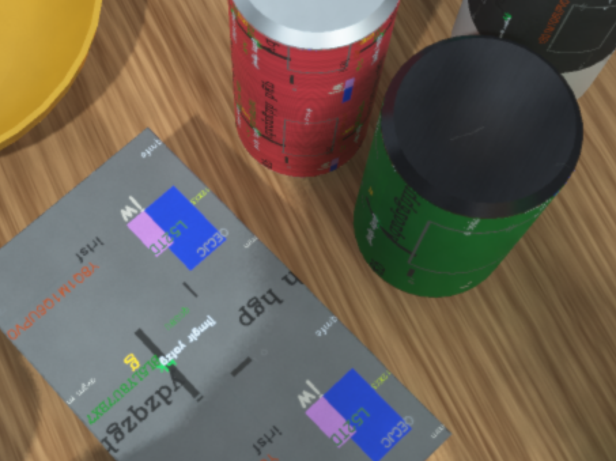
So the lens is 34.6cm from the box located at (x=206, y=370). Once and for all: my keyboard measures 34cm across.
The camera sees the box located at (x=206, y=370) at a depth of 34.6cm.
